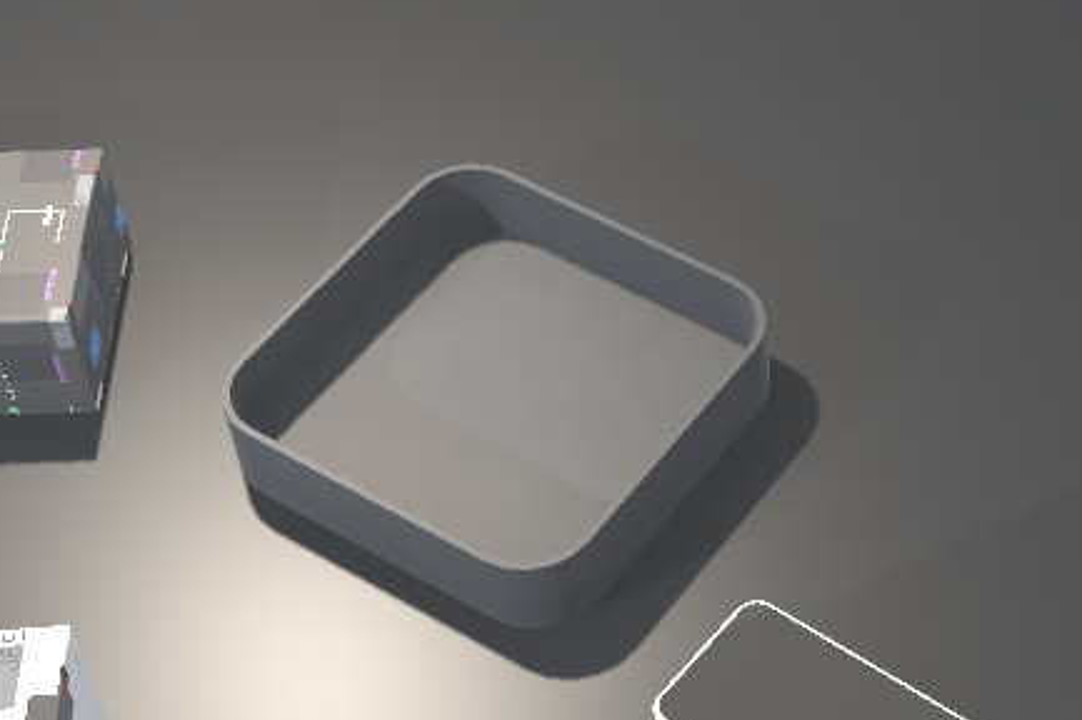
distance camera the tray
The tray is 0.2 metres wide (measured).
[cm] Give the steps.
Physical size ~ 20.0 cm (from the question)
Edge pixels: (315, 285), (688, 488)
Size in the image = sqrt((688 - 315)**2 + (488 - 285)**2) = 425 px
Focal length ~ 2850 px
Depth = focal length * physical size / size in the image = 2850 * 20.0 / 425 = 134.1 cm
